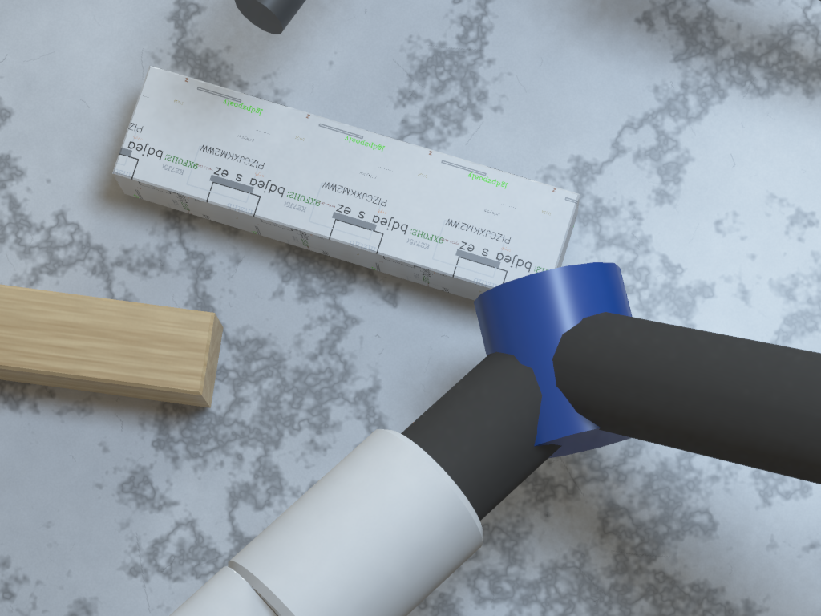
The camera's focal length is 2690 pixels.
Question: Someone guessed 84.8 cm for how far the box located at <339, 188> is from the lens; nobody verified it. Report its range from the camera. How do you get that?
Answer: True size ≈ 5.5 cm
Edges: (326, 254), (364, 129)
Size in pixels = √((364 - 326)² + (254 - 129)²) = 131 px
Distance = focal length × true size / size in pixels = 2690 × 5.5 / 131 = 112.9 cm
